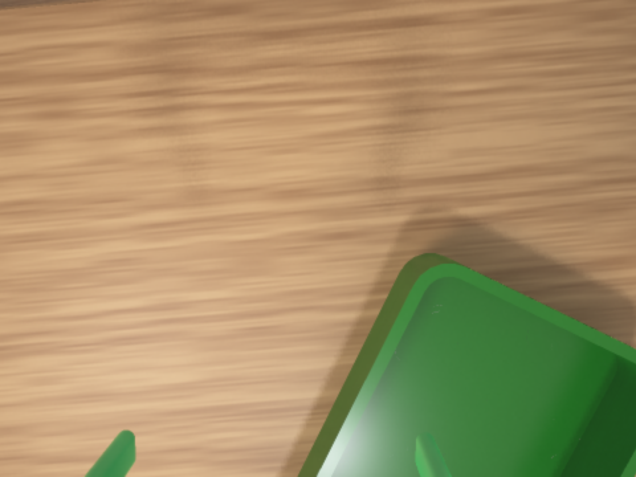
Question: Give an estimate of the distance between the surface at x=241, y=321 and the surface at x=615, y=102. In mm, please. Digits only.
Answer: 197

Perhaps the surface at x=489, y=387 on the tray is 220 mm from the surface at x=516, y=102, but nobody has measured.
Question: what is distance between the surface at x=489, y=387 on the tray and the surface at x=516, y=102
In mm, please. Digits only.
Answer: 131

